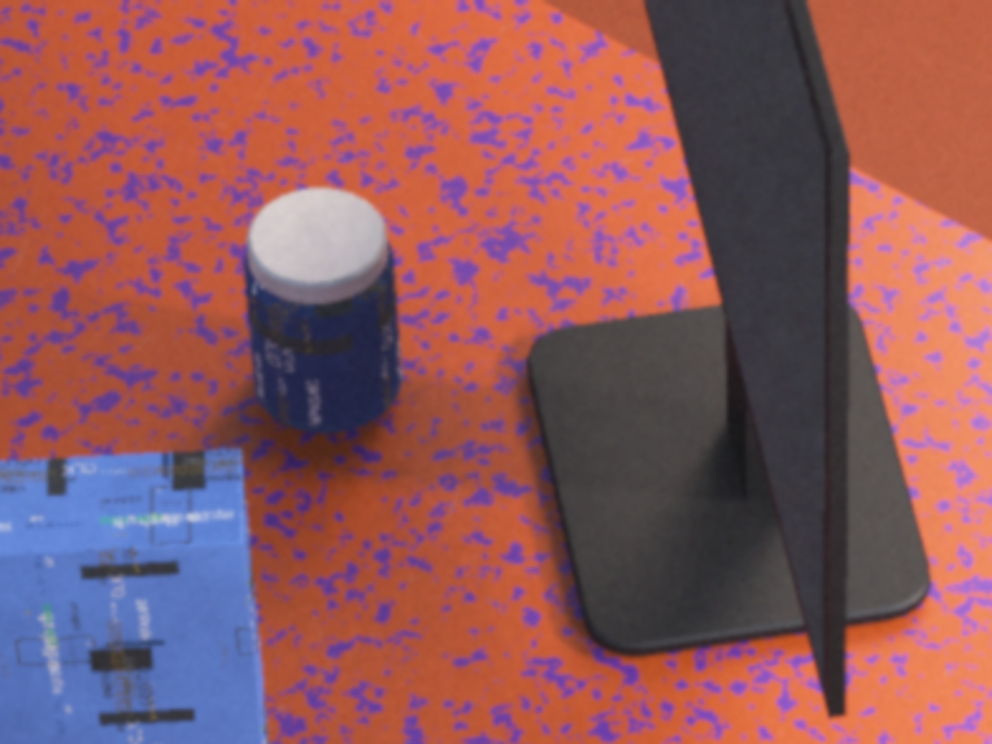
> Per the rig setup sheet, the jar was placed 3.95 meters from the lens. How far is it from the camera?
3.95 meters
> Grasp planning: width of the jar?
About 0.09 meters
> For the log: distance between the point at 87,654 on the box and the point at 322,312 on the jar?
About 0.36 meters
